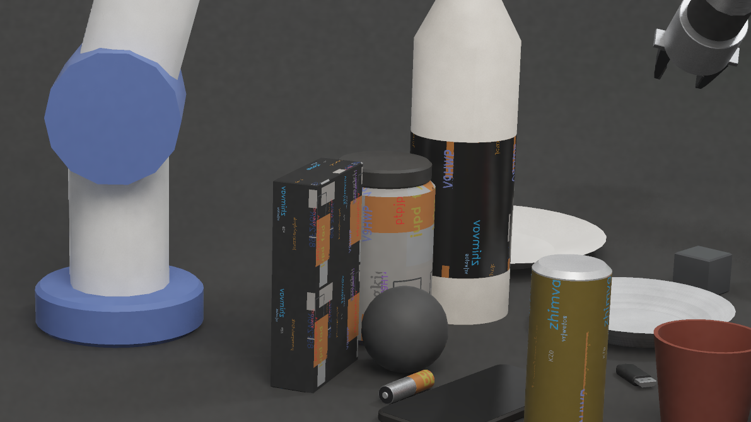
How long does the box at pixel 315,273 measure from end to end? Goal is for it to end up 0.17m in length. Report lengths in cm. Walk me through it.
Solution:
Distance from the camera ~ 136.9 cm
Endpoints: (313, 392), (318, 159)
Apparent size = sqrt((318 - 313)**2 + (392 - 159)**2) = 233 px
Focal length ~ 1840 px
Real size = distance from the camera * apparent size / focal length = 136.9 * 233 / 1840 = 17.3 cm
